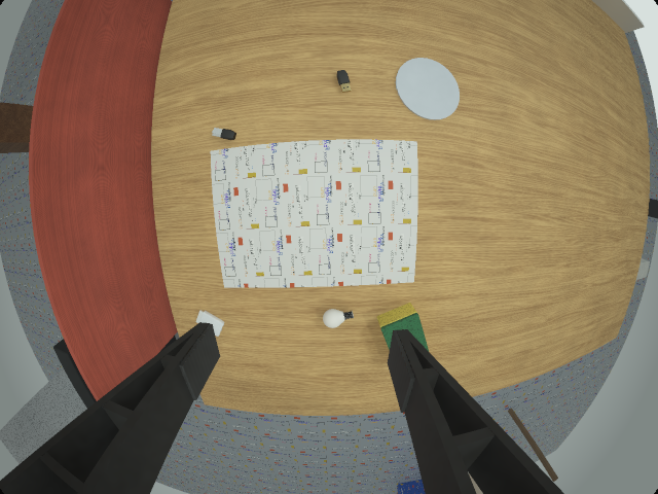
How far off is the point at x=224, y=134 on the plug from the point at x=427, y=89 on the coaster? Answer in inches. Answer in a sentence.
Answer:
The distance from the point at x=427, y=89 on the coaster to the point at x=224, y=134 on the plug is 11.6 inches.
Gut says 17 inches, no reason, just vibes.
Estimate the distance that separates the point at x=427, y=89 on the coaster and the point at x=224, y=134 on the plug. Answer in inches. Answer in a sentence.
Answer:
A straight line from the point at x=427, y=89 on the coaster to the point at x=224, y=134 on the plug would be 11.6 inches long.
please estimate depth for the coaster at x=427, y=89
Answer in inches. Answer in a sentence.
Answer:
The z-distance from the camera to the coaster at x=427, y=89 is 11.8 inches.
